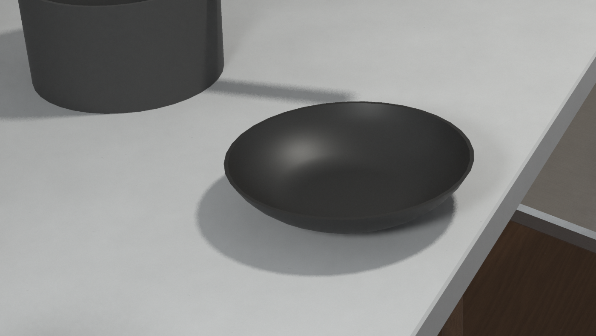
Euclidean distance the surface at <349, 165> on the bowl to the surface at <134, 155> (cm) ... 17.1
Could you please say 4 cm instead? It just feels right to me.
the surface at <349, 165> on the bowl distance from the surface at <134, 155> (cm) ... 17.1
